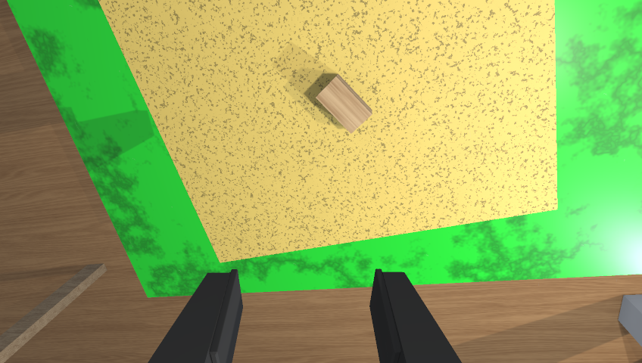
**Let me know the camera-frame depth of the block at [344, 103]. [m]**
0.318

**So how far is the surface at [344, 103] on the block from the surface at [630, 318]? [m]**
1.564

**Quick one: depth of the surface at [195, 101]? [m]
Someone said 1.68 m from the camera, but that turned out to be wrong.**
0.362

